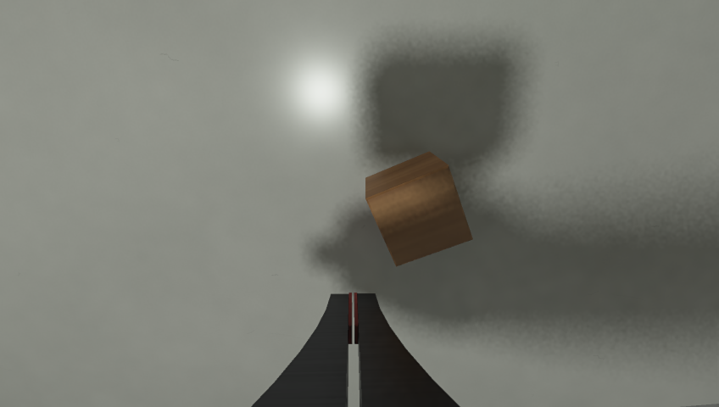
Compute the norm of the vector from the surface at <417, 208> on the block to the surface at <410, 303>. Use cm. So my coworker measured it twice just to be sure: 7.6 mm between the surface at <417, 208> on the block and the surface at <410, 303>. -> It looks closer to 7.6 cm, so I'd double-check that 7.6 mm.
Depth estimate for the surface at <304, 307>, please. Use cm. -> 15.4 cm
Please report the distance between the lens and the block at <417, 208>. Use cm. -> 9.9 cm
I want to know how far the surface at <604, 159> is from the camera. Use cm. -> 12.3 cm
